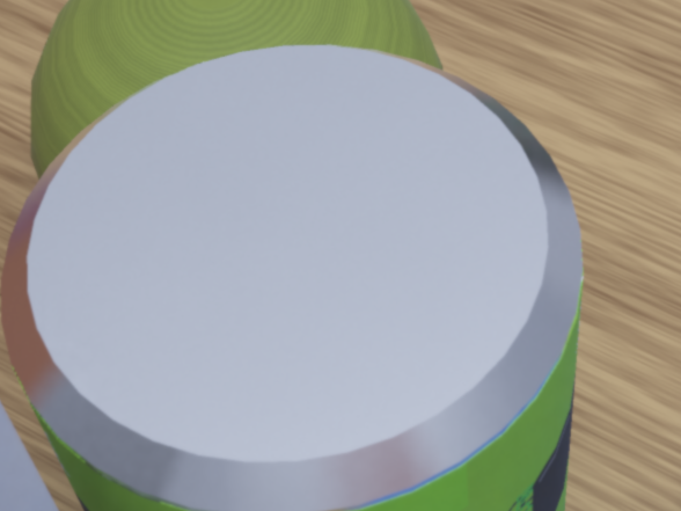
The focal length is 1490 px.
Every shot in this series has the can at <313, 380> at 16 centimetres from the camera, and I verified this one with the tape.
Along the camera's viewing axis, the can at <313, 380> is 16 centimetres out.
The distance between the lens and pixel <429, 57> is 28.4 centimetres.
